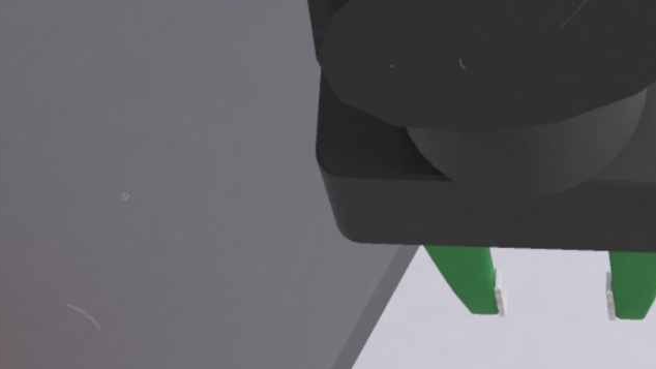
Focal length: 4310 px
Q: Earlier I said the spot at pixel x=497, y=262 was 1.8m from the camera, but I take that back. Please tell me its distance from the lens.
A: 2.101m
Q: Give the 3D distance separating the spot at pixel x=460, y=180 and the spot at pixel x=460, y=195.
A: 0.017m
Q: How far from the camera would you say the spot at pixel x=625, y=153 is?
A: 0.932m
